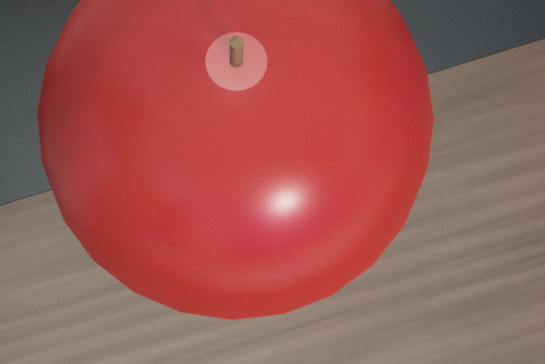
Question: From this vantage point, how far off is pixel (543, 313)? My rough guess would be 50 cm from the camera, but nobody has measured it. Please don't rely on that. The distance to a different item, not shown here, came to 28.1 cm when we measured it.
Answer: 40.6 cm

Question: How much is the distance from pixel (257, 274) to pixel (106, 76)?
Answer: 4.7 cm

